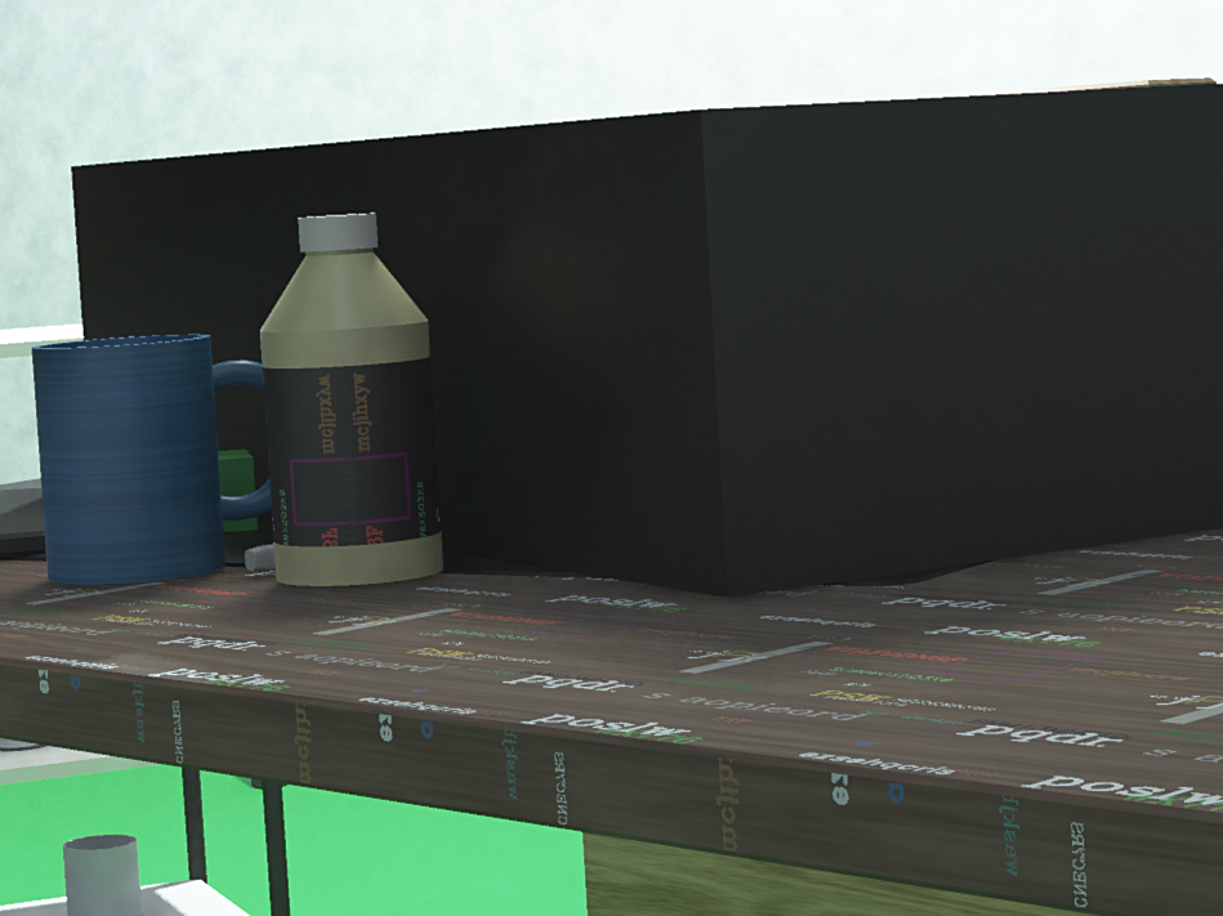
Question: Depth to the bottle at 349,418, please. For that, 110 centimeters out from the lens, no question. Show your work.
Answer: Depth ≈ 110.0 cm (given)
There's nothing to calculate: the depth is 110.0 cm.
